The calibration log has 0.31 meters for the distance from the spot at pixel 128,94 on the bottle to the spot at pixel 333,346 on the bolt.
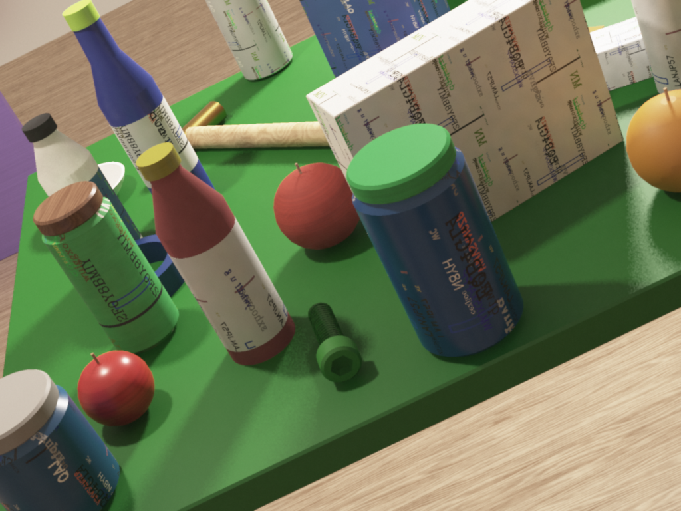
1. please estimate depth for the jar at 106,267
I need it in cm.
About 69.9 cm
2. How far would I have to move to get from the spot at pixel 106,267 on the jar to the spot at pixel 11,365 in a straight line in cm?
About 15.2 cm
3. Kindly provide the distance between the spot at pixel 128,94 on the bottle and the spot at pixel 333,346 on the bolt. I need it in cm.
31 cm
